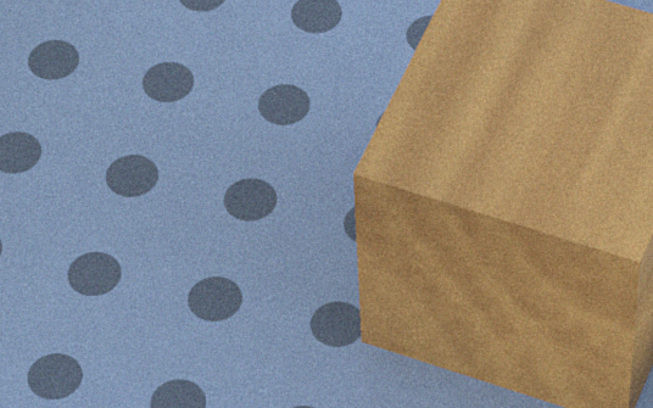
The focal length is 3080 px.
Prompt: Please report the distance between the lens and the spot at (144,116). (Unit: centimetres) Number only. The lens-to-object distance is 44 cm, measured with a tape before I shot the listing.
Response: 44

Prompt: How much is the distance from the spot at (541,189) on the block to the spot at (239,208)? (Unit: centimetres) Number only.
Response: 6.1

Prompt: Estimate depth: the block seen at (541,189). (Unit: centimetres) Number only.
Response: 38.3

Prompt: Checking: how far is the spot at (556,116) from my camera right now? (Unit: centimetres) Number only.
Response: 38.9

